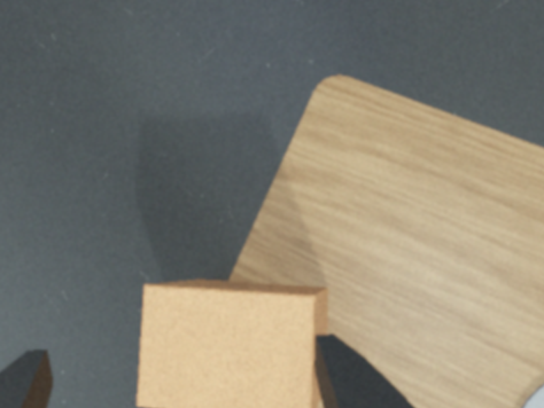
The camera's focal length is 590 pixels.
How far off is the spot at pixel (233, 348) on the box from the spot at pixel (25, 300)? 17.7 centimetres
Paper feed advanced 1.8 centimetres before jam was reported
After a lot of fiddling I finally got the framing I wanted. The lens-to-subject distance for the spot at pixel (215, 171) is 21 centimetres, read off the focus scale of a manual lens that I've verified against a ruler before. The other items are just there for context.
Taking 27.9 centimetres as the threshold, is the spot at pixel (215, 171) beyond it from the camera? no
